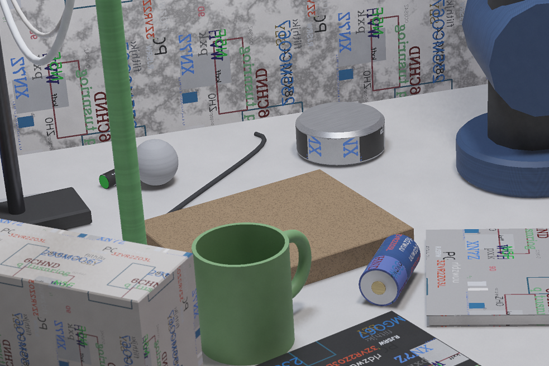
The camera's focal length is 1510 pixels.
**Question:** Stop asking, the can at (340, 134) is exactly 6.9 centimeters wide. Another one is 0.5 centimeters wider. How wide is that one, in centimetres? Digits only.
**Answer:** 7.4

